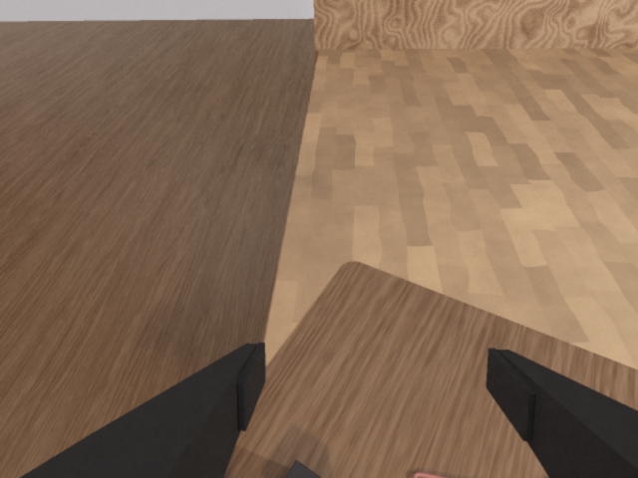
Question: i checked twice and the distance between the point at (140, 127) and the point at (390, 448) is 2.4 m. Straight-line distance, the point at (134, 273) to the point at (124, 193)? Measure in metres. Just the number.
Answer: 0.54

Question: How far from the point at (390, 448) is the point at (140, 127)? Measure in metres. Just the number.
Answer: 2.4

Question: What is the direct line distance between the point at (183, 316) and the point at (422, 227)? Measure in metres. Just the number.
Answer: 1.016

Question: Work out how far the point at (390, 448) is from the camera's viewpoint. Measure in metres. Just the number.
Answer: 0.339

